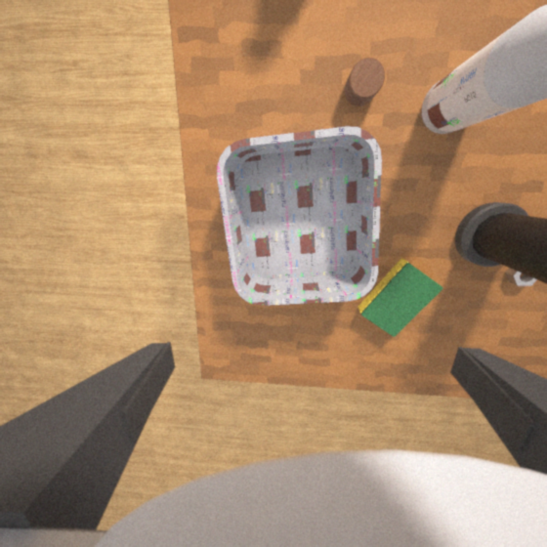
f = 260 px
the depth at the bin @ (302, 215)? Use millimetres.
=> Close to 388 millimeters.
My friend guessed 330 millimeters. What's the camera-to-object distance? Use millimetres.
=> The bin @ (302, 215) sits about 388 millimeters away.
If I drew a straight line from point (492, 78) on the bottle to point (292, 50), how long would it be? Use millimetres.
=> I'd say 228 millimeters.
